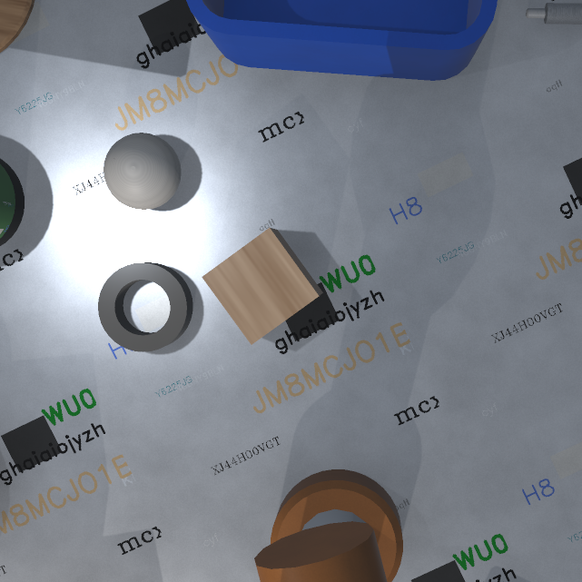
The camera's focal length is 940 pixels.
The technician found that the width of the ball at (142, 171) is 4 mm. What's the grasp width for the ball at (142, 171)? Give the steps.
4 mm can't be right, so I'll go by the picture.
Depth ≈ 52.0 cm
Edges: (115, 143), (169, 198)
Span in the image = √((169 - 115)² + (198 - 143)²) = 77 px
Actual span = depth · span in the image / focal length = 52.0 · 77 / 940 = 4.3 cm
